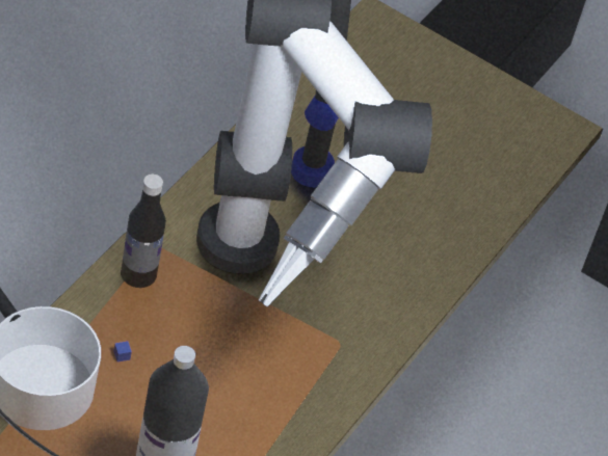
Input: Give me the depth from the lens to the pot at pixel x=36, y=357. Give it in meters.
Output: Roughly 3.6 meters.
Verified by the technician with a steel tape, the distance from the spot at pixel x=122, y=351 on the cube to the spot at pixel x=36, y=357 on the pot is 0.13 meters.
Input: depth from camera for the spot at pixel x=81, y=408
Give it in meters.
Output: Roughly 3.41 meters.
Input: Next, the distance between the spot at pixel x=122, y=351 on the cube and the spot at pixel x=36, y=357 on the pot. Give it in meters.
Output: 0.13 meters.
